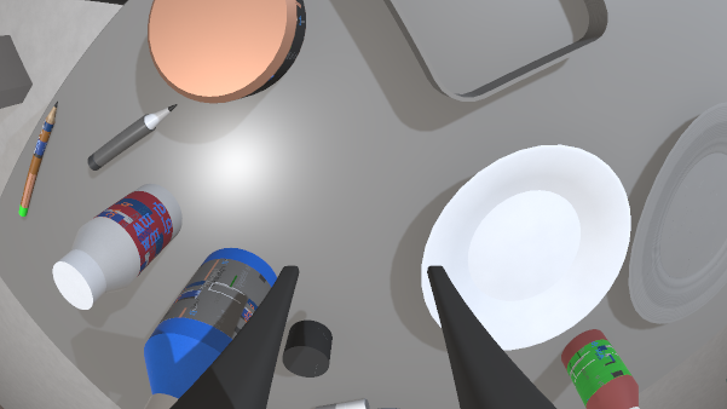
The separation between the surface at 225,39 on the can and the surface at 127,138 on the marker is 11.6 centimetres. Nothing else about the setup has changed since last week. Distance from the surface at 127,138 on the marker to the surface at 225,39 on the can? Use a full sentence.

From the surface at 225,39 on the can to the surface at 127,138 on the marker it is 11.6 centimetres.

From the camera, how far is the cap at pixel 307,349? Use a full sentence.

The depth of the cap at pixel 307,349 is 26.2 centimetres.

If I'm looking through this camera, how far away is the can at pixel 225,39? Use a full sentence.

The camera sees the can at pixel 225,39 at a depth of 17.1 centimetres.

